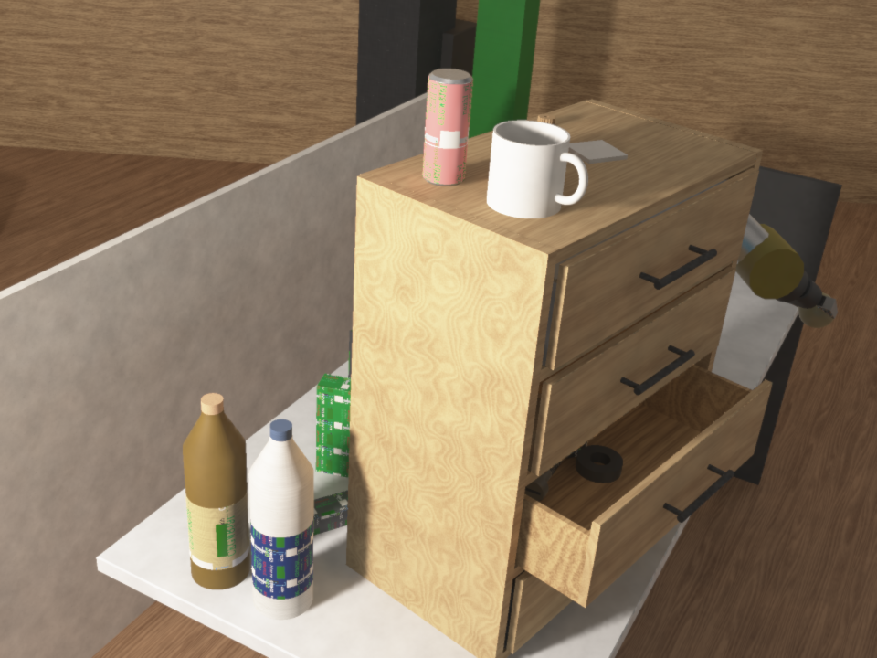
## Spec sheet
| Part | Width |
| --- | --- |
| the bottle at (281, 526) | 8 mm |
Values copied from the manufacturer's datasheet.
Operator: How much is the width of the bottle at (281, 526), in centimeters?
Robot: That 8 mm doesn't fit this picture. I'd estimate 8 centimetres.
